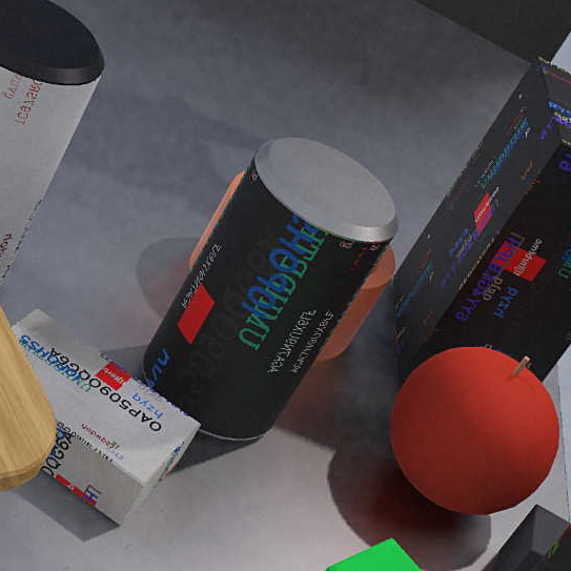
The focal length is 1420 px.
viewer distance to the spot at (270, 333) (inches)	22.8
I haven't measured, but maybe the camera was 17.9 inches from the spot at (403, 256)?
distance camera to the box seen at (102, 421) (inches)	21.7
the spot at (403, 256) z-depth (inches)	32.5
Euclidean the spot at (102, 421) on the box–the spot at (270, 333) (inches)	3
